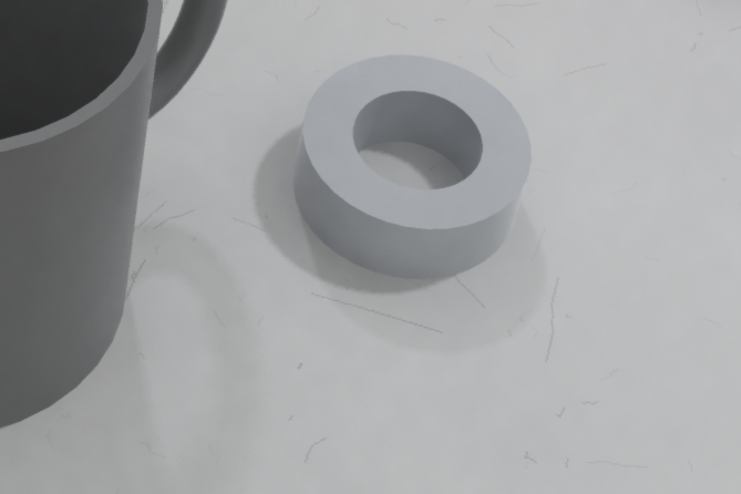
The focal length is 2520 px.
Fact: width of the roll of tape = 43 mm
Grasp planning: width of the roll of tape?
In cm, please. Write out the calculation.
Actual span ≈ 4.3 cm (as stated)
There's nothing to calculate: the width is 4.3 cm.
